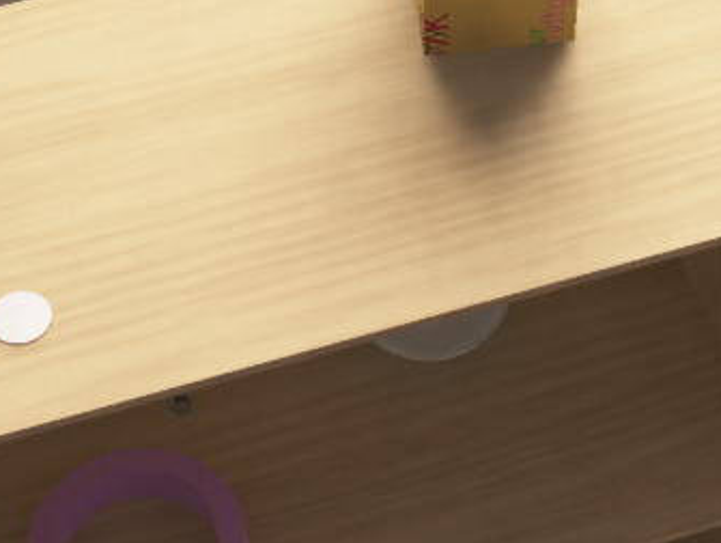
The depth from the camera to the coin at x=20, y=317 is 89.7 cm.
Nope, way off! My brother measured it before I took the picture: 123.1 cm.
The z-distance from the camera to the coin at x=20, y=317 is 123.1 cm.
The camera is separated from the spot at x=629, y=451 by 154.5 cm.
